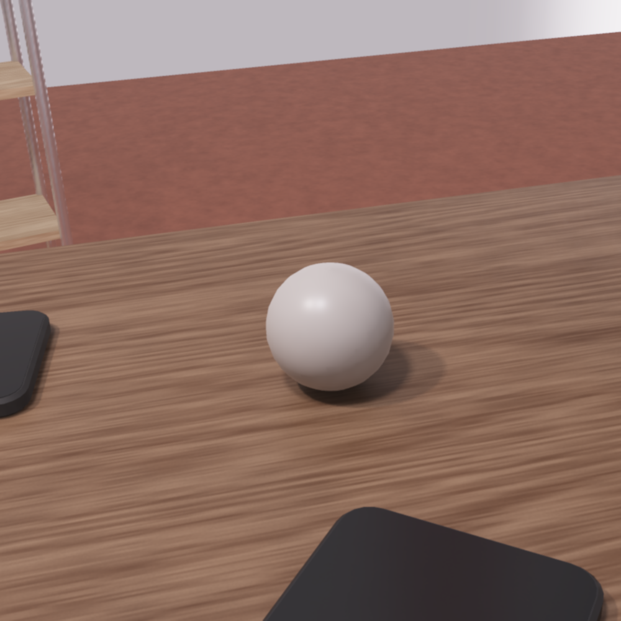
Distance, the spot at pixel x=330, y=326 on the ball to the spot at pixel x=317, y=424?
Taking depth into account, the spot at pixel x=330, y=326 on the ball and the spot at pixel x=317, y=424 are 3.6cm apart.

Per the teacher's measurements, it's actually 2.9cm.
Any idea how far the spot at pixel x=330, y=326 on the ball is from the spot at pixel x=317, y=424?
Between the spot at pixel x=330, y=326 on the ball and the spot at pixel x=317, y=424, the distance is 2.9cm.

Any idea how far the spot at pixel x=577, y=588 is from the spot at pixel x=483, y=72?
Between the spot at pixel x=577, y=588 and the spot at pixel x=483, y=72, the distance is 356.5cm.

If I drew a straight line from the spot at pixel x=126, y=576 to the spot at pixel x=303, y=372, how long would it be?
The Euclidean distance from the spot at pixel x=126, y=576 to the spot at pixel x=303, y=372 measures 7.9cm.

